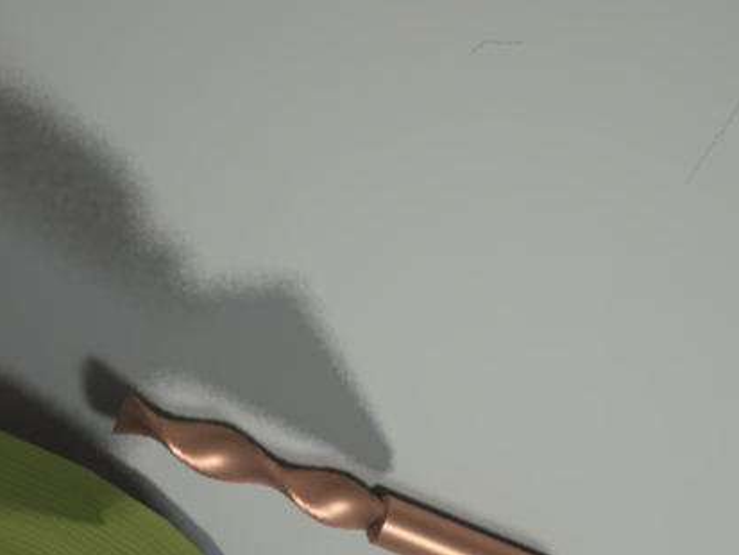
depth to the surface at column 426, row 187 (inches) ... 7.4
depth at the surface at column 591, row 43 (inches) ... 7.5
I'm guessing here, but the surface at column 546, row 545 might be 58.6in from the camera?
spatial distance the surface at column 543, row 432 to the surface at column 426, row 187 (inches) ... 2.7
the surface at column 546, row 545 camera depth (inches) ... 7.9
